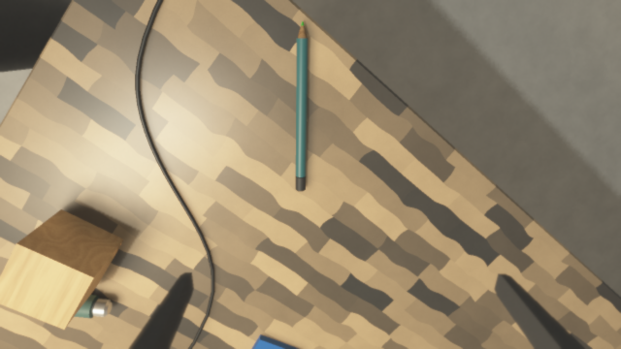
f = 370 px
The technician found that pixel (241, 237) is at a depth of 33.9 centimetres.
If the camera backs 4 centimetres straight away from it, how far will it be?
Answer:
37.9 centimetres
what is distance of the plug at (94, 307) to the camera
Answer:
33.4 centimetres
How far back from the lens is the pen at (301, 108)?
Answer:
29.3 centimetres
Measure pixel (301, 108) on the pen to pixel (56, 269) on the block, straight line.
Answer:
22.1 centimetres
